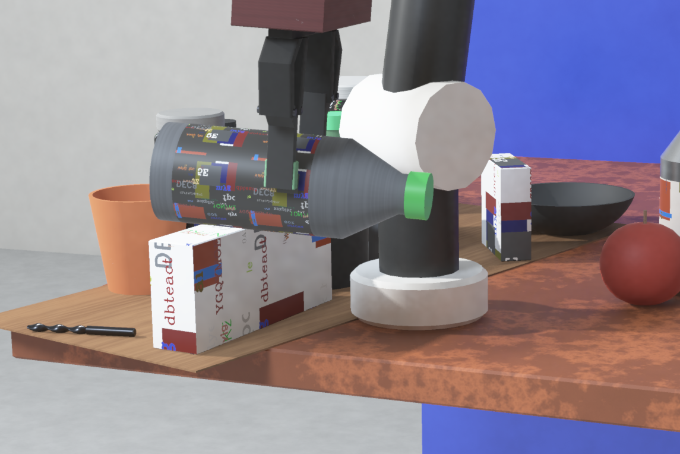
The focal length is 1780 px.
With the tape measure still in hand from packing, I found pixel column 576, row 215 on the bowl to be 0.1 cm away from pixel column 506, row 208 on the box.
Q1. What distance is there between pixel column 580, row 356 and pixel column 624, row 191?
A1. It comes to 0.45 m.

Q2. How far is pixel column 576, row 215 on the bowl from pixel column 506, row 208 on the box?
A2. I think there's been a mix-up: it looks like 0.1 m, not 0.1 cm.

